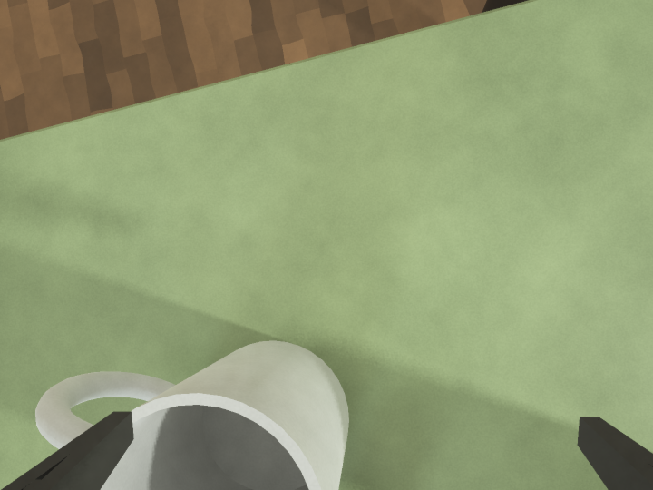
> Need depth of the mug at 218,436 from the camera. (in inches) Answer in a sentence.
Seen from the camera, the mug at 218,436 lies at a depth of 8.9 in.
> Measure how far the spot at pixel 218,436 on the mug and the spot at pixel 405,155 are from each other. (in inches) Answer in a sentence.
The Euclidean distance from the spot at pixel 218,436 on the mug to the spot at pixel 405,155 measures 6 in.
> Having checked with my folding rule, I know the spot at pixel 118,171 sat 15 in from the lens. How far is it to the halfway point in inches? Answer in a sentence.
Going by the figure you gave, it's 7.5 in.
